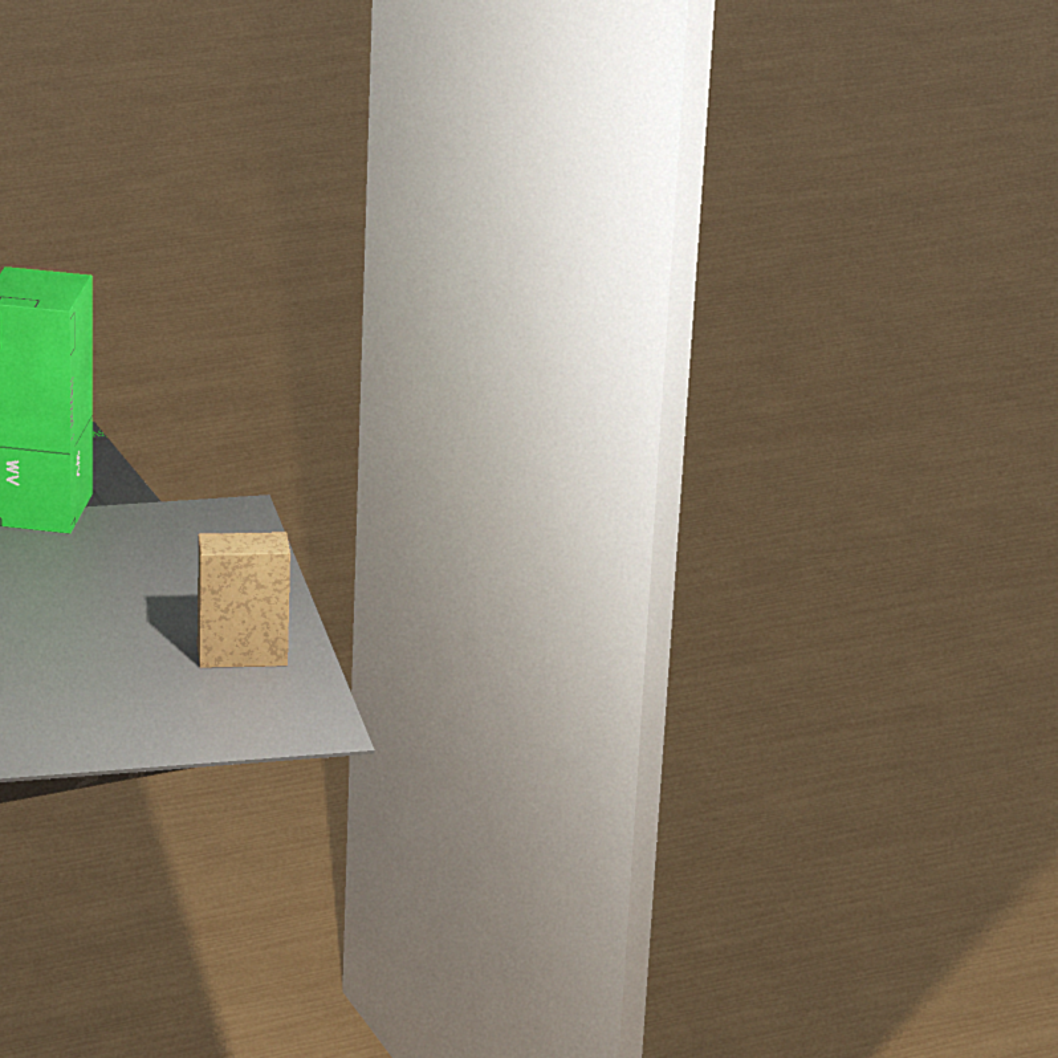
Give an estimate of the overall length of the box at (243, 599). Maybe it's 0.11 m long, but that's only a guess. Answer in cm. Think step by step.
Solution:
Distance ≈ 316.9 cm
Endpoints: (243, 533), (243, 666)
Apparent span = 666 − 533 = 133 px
Focal length ≈ 4360 px
Actual span = distance × apparent span ÷ focal length = 316.9 × 133 ÷ 4360 = 9.7 cm
